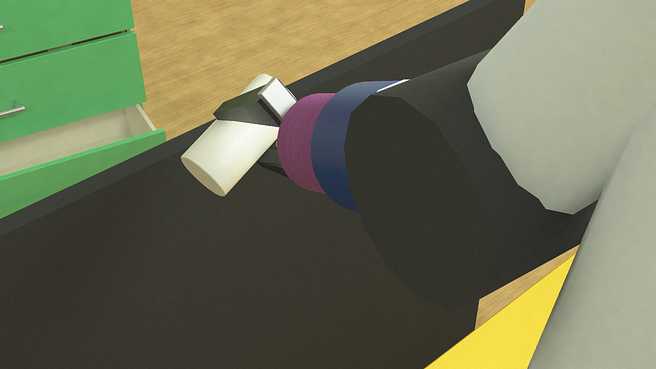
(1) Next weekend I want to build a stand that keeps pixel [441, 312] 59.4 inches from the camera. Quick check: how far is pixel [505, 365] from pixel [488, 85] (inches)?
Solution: Around 21.9 inches, point to point.
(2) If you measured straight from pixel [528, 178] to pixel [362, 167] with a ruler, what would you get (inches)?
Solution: I get 3.3 inches.
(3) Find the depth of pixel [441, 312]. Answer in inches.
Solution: 50 inches, roughly.
